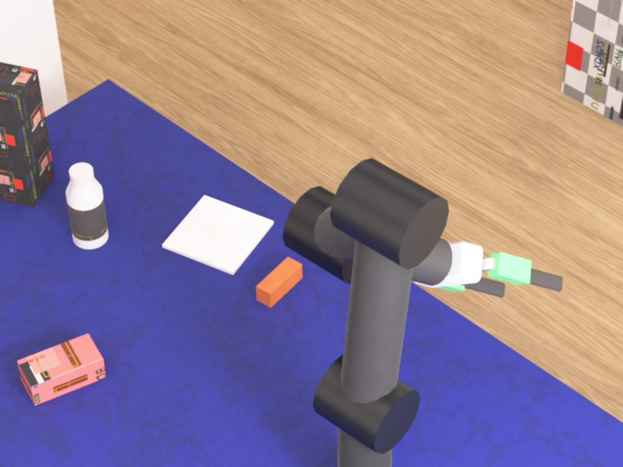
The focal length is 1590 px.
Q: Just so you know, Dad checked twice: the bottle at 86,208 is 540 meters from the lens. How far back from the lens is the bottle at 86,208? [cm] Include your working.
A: 540 meters can't be right, so I'll go by the picture.
Actual span ≈ 4.5 cm
Edge pixels: (68, 208), (104, 203)
Span in pixels = √((104 − 68)² + (208 − 203)²) = 36 px
Depth = focal length × actual span / span in pixels = 1590 × 4.5 / 36 = 198.8 cm
